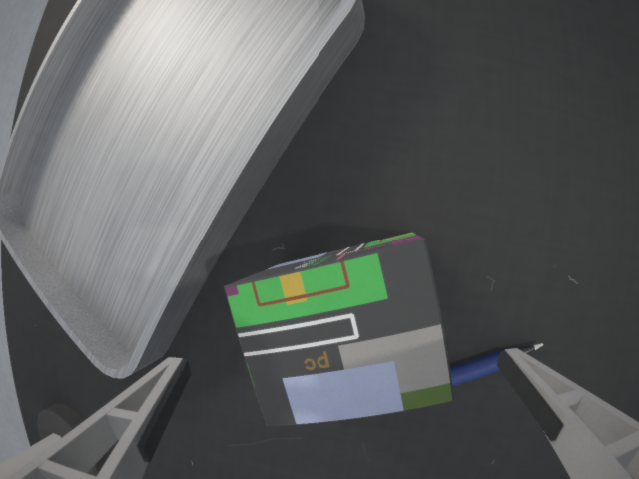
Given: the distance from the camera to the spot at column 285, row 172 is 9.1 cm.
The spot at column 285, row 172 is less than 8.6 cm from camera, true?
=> Nope.
